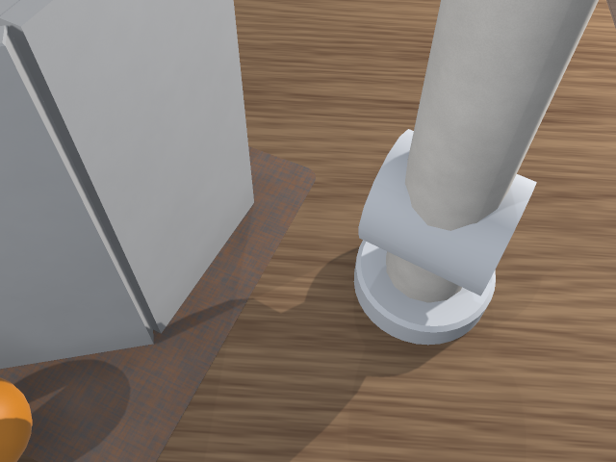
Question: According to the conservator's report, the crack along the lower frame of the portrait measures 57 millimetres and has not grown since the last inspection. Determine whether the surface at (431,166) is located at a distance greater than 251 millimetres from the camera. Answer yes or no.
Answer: yes

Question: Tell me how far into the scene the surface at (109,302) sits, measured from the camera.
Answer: 476 millimetres

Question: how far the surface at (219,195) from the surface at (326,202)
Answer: 134 millimetres

